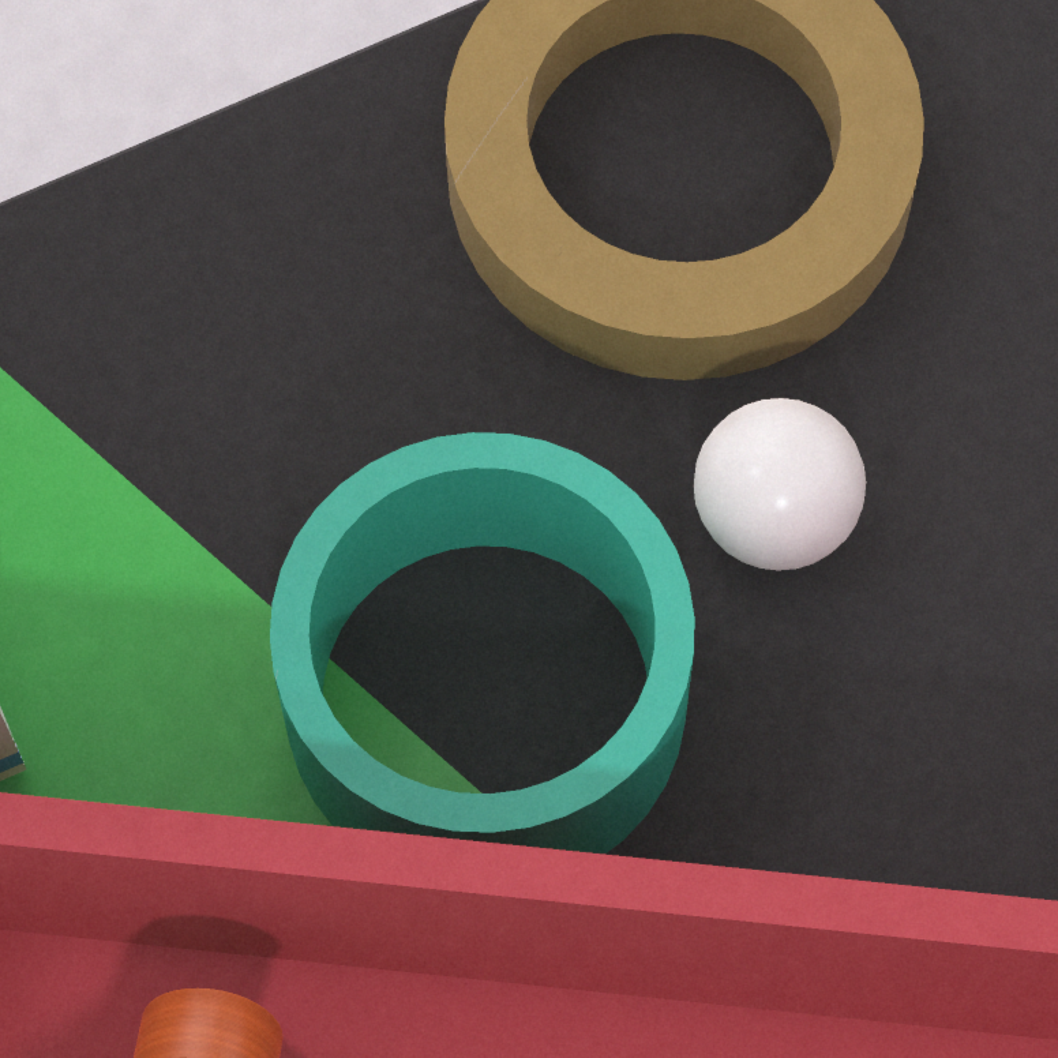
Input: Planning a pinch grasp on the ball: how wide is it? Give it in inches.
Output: 1.5 inches, roughly.
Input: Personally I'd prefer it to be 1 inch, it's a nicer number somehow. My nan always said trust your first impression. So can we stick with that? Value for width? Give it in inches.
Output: It measures about 1.5 inches.
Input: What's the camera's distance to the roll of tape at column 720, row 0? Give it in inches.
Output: 32.9 inches from the camera.
